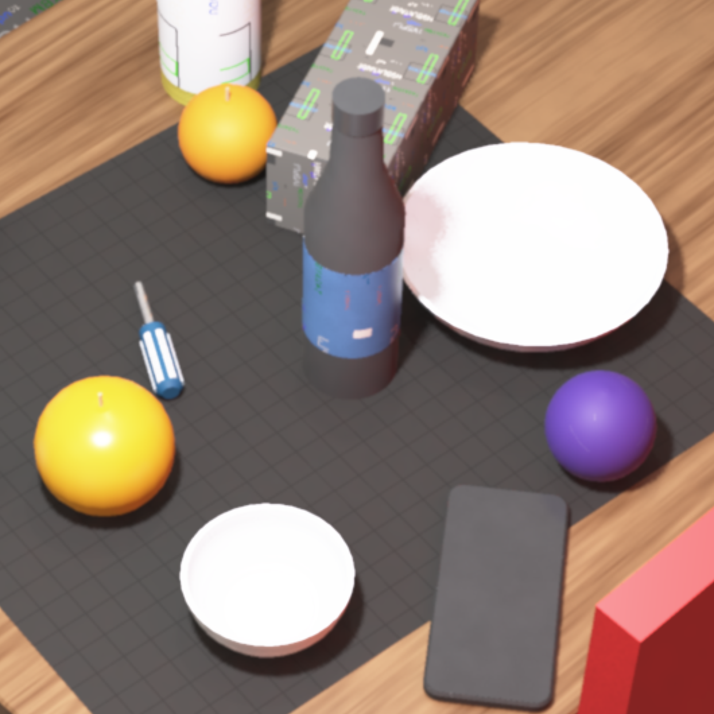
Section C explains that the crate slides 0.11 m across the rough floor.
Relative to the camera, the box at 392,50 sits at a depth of 1.68 m.
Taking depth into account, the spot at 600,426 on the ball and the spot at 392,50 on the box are 0.33 m apart.
